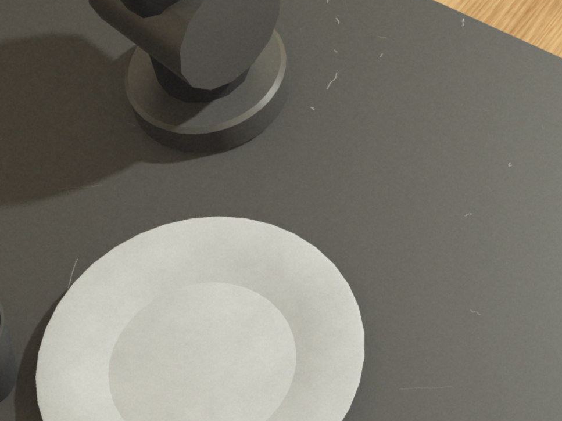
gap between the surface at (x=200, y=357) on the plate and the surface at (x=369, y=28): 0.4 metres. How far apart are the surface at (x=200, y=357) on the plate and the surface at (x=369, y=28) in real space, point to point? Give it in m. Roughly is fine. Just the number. 0.4
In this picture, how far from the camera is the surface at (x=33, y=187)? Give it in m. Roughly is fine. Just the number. 1.7
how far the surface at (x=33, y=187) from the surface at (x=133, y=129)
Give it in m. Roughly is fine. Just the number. 0.1
